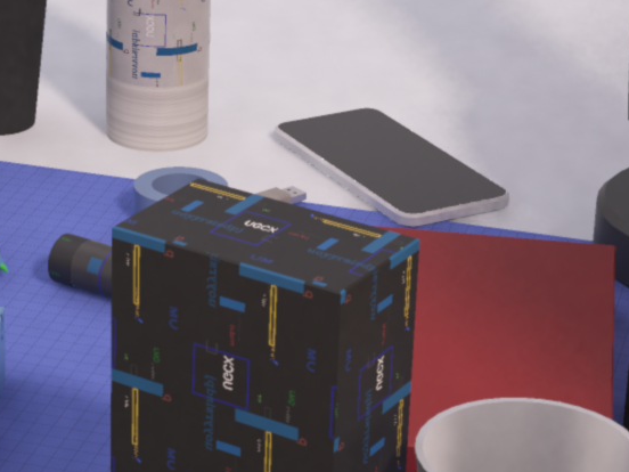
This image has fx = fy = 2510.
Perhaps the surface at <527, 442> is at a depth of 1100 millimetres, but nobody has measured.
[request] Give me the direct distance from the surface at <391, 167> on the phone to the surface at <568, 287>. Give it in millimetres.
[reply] 226 millimetres
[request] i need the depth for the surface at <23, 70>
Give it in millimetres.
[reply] 1457 millimetres
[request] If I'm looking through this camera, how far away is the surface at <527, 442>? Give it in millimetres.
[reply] 994 millimetres
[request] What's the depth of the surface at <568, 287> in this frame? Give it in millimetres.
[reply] 1225 millimetres
